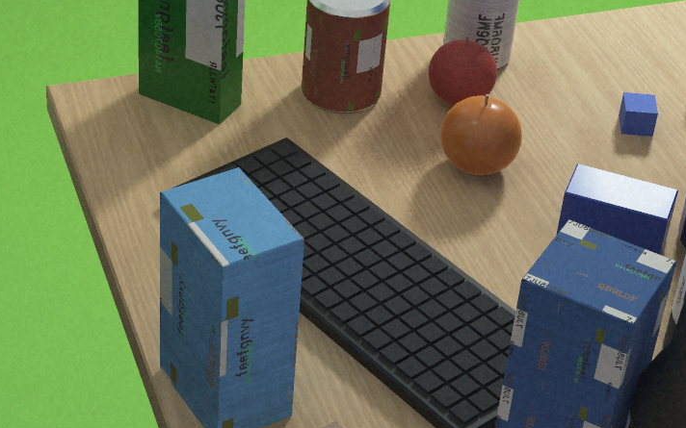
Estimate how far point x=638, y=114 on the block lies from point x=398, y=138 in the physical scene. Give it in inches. 8.6 inches
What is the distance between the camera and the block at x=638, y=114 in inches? 59.6 inches
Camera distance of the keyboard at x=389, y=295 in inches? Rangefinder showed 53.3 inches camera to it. 53.3 inches
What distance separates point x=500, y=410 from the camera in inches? 45.4 inches
